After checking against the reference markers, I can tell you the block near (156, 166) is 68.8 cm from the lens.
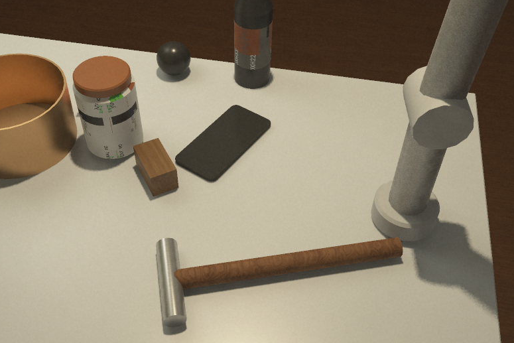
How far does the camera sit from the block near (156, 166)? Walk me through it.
Distance from the camera ≈ 68.8 cm (as stated)
Answer: 68.8 cm
